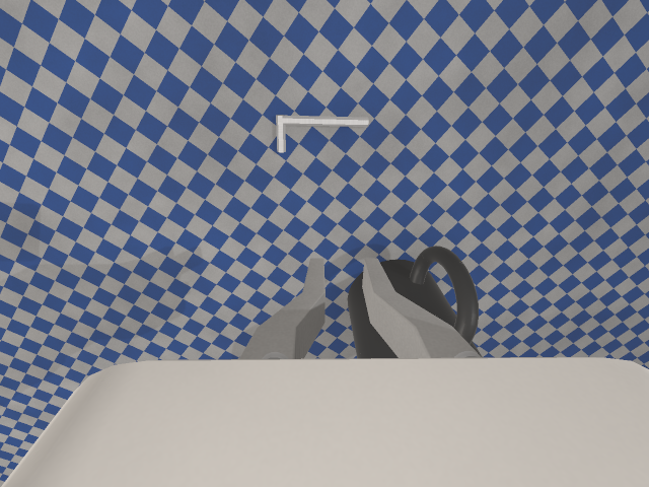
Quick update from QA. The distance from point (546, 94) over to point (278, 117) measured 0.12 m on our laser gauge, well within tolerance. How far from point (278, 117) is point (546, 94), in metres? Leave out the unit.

0.12

